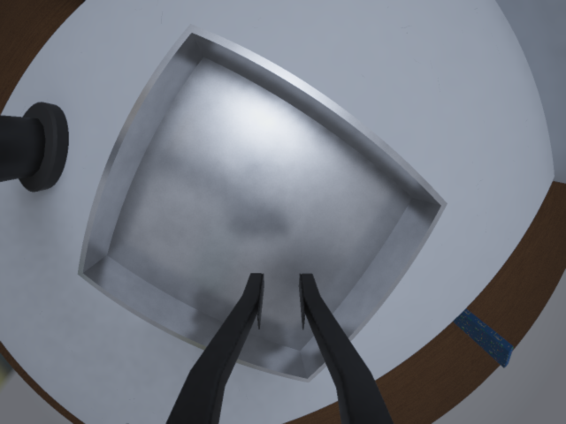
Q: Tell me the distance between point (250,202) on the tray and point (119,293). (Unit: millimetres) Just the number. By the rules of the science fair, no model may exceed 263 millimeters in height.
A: 131
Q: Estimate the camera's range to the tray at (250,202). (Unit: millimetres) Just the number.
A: 172
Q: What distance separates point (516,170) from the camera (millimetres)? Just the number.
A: 208
